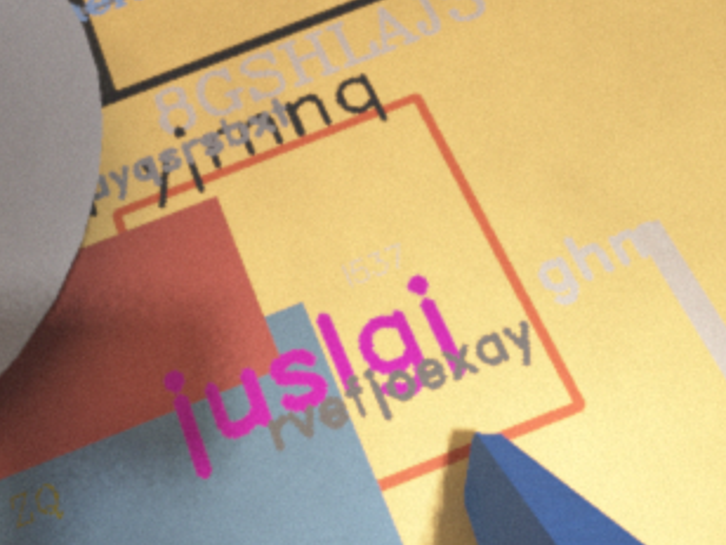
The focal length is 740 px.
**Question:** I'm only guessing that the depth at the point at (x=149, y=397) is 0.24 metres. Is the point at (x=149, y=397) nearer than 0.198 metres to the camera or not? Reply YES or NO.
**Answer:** YES

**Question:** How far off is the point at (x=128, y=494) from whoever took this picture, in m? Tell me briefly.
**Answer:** Estimated at 0.151 metres.

